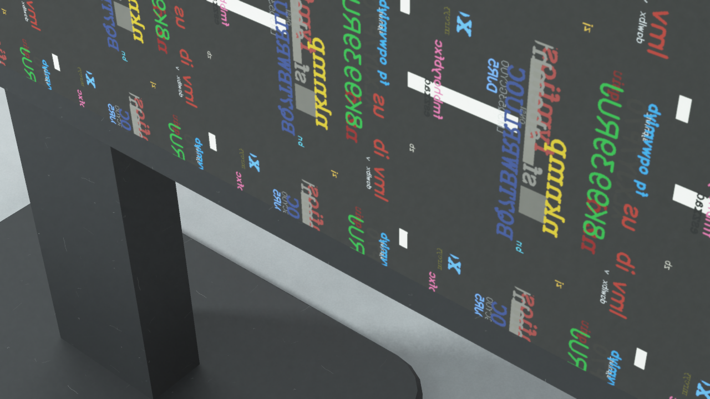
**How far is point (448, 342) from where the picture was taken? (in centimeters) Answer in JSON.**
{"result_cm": 52.1}

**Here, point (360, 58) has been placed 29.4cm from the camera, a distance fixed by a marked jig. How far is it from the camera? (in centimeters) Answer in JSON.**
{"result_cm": 29.4}

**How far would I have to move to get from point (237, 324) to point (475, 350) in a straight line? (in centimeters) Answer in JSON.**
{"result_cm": 9.8}

